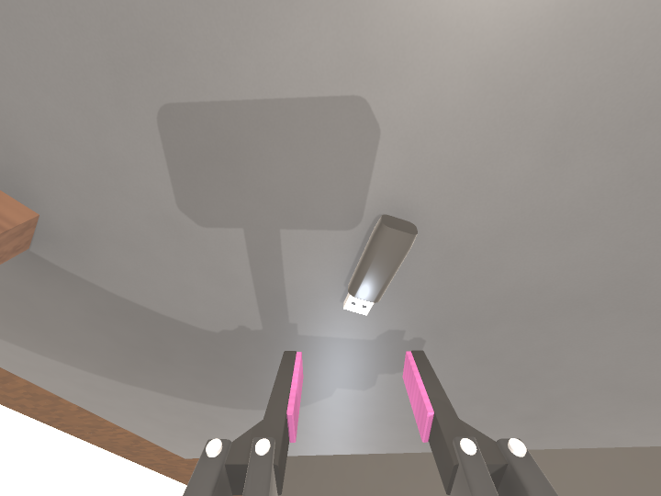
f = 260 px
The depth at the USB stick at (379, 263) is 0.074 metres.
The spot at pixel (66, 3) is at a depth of 0.054 metres.
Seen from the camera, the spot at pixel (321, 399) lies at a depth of 0.144 metres.
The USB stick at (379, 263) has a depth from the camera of 0.074 metres.
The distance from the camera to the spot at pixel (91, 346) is 0.142 metres.
